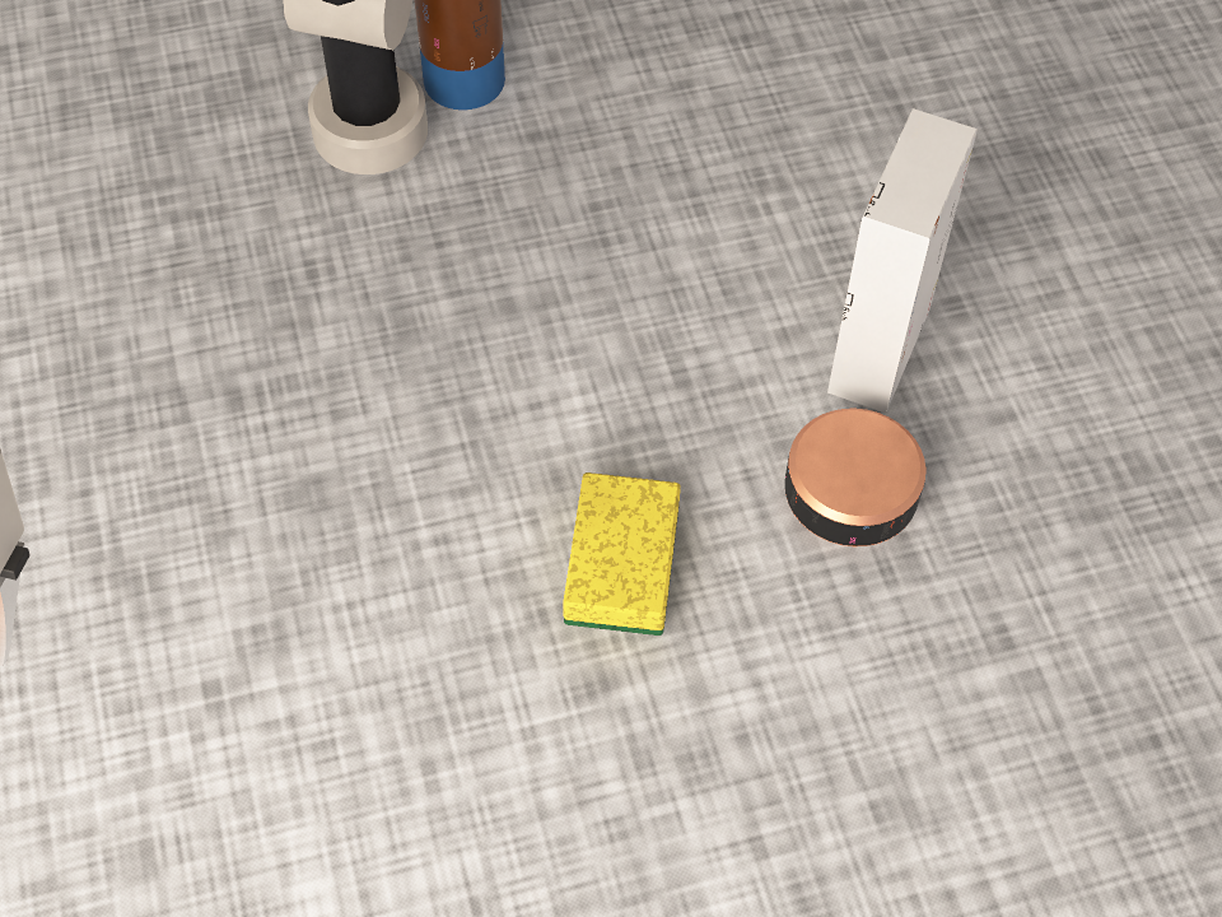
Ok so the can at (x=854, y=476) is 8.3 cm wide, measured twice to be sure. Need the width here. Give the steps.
Actual span ≈ 8.3 cm (given)
Answer: 8.3 cm
